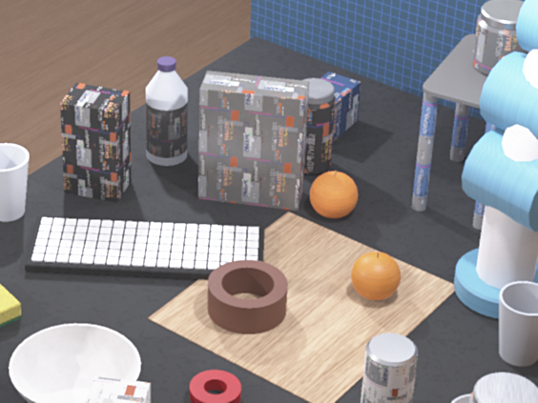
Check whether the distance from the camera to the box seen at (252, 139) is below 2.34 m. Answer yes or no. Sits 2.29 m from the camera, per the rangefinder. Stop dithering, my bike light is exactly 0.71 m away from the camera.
yes
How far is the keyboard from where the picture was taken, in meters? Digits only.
2.24
